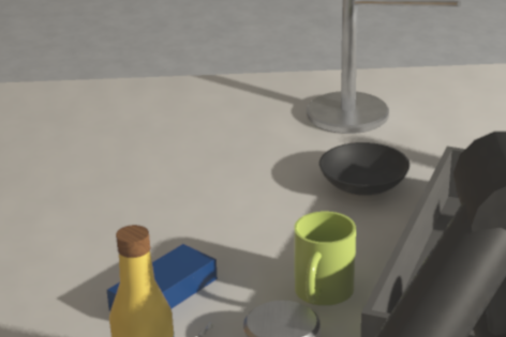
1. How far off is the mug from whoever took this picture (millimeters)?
1290 millimeters
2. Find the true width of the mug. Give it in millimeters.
69 millimeters
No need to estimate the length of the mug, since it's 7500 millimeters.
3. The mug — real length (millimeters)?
Roughly 111 millimeters. The 7500 millimeters figure must have the wrong number or unit.
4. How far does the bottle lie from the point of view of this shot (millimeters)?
1048 millimeters
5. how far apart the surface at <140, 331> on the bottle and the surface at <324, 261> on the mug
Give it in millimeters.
303 millimeters
